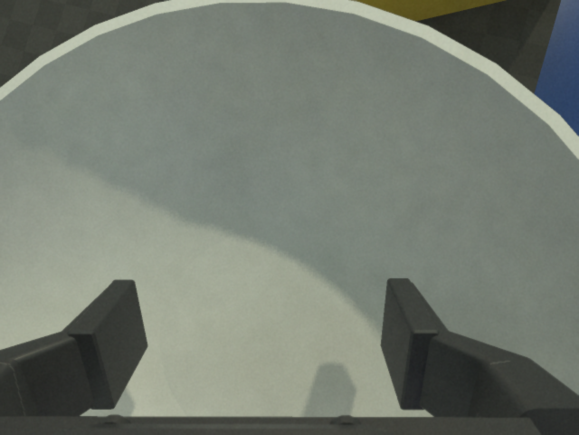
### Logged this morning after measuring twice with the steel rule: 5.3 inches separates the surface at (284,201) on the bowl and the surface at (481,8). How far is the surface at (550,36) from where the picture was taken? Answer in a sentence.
The surface at (550,36) is at a depth of 6.6 inches.

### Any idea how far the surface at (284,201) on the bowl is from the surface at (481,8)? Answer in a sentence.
A string stretched from the surface at (284,201) on the bowl to the surface at (481,8) would measure 5.3 inches.

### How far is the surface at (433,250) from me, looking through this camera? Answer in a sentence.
The camera is separated from the surface at (433,250) by 5.9 inches.

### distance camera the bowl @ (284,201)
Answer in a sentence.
The distance from the camera to the bowl @ (284,201) is 6.7 inches.

